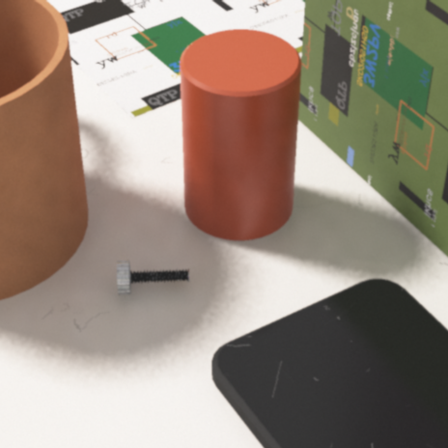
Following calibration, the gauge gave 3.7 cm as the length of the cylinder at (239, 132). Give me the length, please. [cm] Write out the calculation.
Real size = 3.7 cm, as given
So the length is 3.7 cm.
